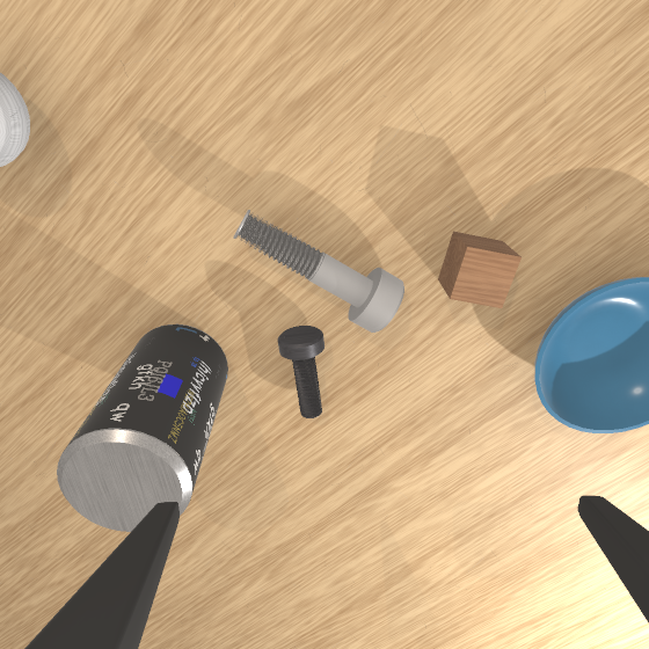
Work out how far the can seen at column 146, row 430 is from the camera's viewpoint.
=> 9.4 inches
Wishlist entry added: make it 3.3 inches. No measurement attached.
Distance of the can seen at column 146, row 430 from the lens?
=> 9.4 inches
